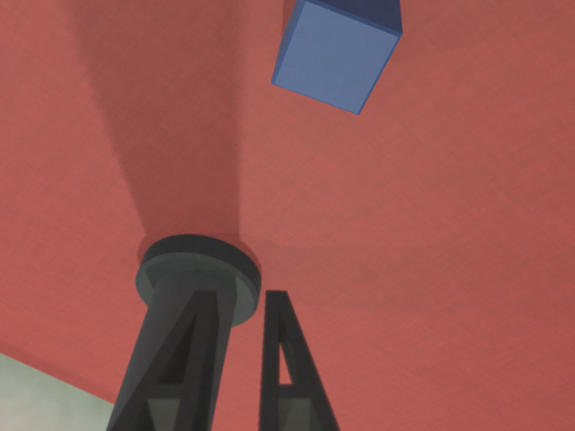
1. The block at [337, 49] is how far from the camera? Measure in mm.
232 millimeters
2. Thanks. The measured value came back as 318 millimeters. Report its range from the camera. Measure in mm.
318 millimeters
